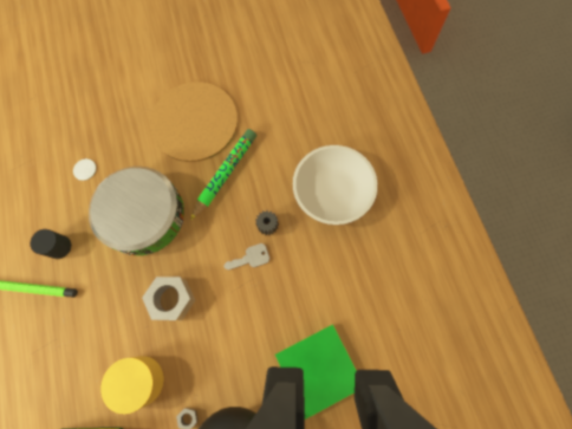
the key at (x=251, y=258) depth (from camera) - 395 millimeters
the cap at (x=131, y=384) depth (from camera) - 343 millimeters
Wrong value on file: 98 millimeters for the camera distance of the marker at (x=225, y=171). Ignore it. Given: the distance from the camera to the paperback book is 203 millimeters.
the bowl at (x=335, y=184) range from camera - 412 millimeters
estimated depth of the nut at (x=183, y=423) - 356 millimeters
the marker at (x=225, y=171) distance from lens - 412 millimeters
